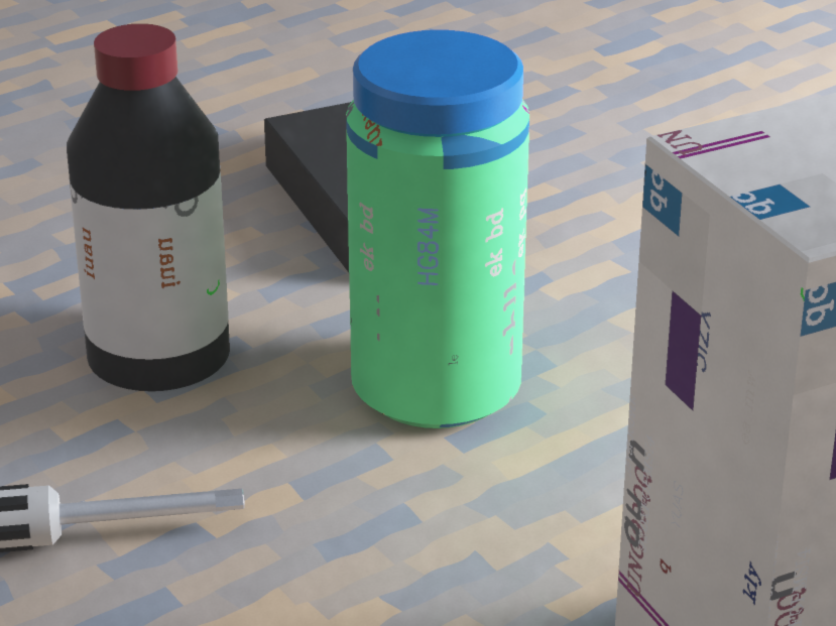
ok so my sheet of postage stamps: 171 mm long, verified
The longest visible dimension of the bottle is 142 mm.
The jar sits 710 mm from the camera.
